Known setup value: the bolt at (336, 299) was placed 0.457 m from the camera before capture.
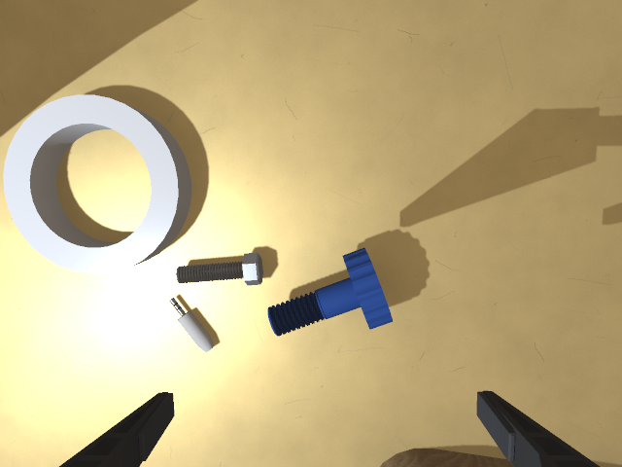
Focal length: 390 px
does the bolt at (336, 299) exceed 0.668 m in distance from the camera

nope

